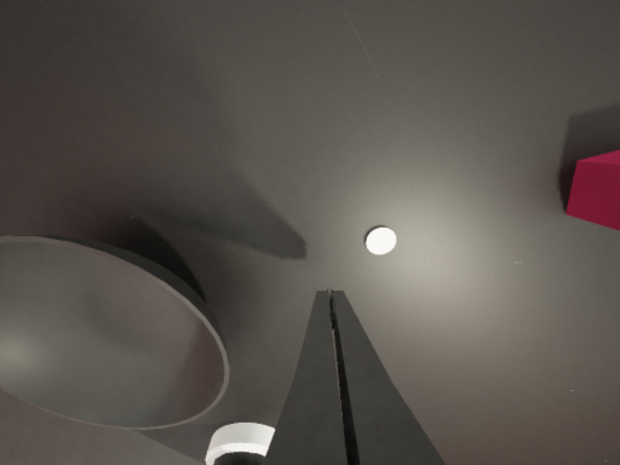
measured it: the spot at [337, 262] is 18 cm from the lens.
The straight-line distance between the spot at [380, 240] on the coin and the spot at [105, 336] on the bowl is 28 cm.
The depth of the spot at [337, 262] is 18 cm.
